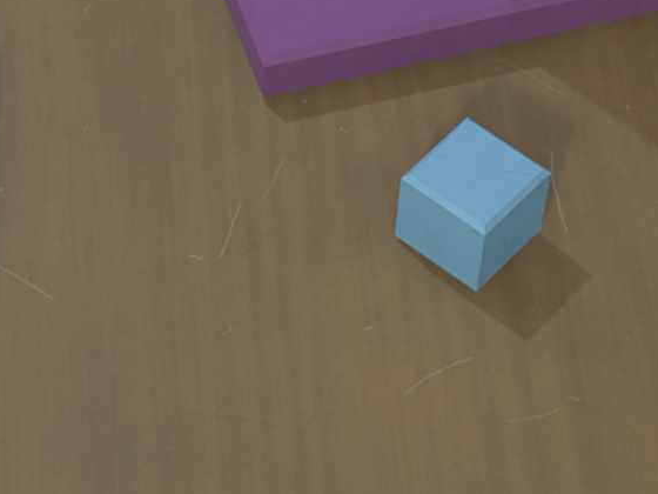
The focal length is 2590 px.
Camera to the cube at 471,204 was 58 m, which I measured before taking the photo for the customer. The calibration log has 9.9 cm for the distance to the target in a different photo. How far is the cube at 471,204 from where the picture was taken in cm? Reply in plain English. I think there's been a mix-up: it looks like 57.9 cm, not 58 m.
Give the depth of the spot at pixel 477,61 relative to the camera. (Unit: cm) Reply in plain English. 63.6 cm, roughly.
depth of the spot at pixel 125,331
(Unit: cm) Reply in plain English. 58.4 cm.
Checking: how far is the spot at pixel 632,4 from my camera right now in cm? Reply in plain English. It's about 64.1 cm away.
